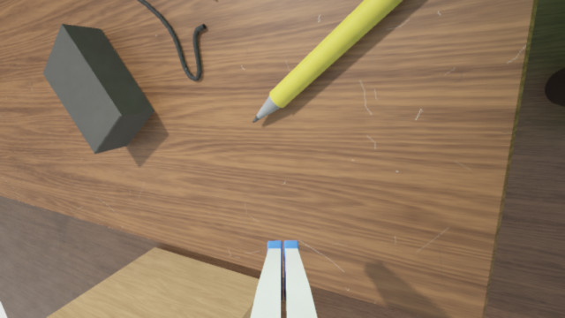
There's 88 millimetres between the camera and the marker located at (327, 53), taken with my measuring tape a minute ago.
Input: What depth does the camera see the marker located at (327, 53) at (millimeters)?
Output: 88
